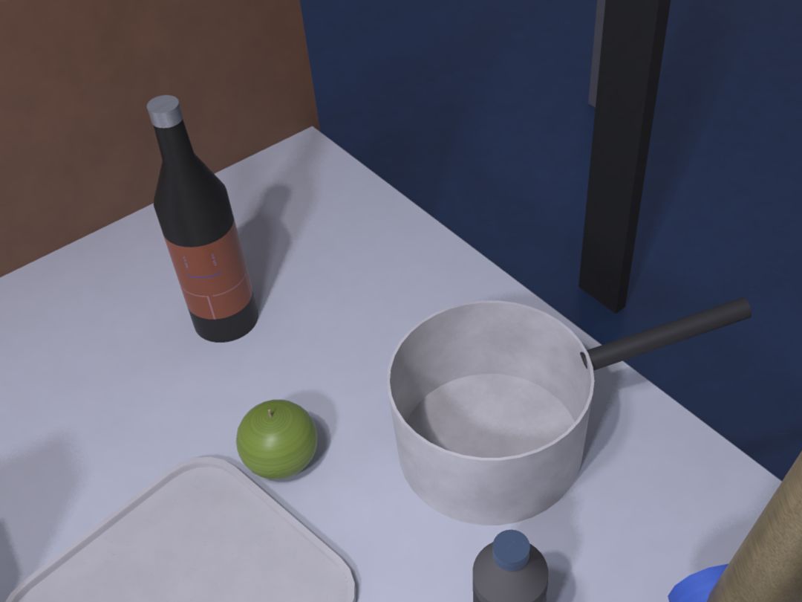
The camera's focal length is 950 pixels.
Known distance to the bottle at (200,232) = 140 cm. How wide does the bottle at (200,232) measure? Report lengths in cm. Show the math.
Depth = 140.0 cm (from the question)
Endpoints: (162, 229), (230, 207)
Apparent span = sqrt((230 - 162)**2 + (229 - 207)**2) = 71 px
Physical span = depth * apparent span / focal length = 140.0 * 71 / 950 = 10.5 cm
